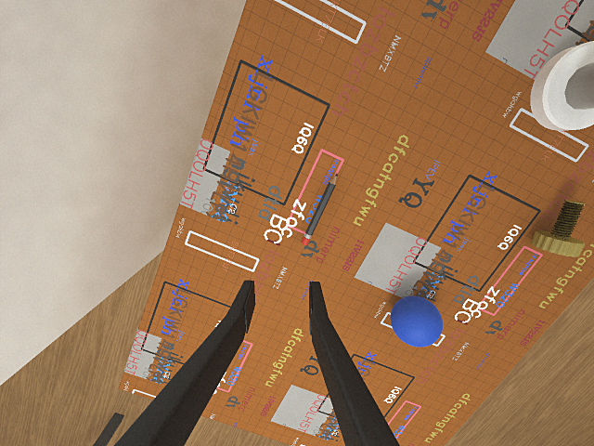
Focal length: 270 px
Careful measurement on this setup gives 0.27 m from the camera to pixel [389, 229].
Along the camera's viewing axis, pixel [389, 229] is 0.27 m out.
